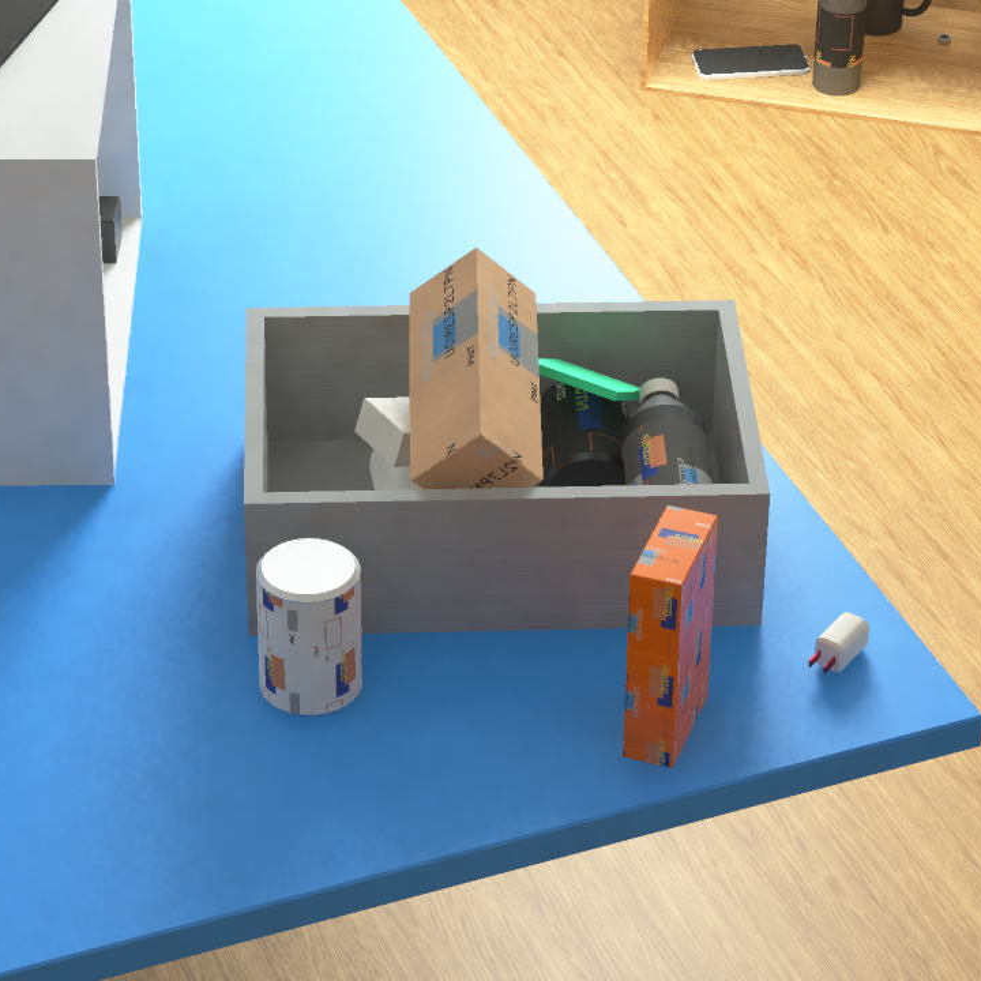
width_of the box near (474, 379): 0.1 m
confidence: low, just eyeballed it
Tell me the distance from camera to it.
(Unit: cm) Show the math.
Actual size ≈ 9.4 cm
Opposite edges: (410, 369), (537, 366)
Apparent size = √((537 − 410)² + (369 − 366)²) = 127 px
Focal length ≈ 3730 px
Depth = focal length × actual size ÷ apparent size = 3730 × 9.4 ÷ 127 = 276.1 cm
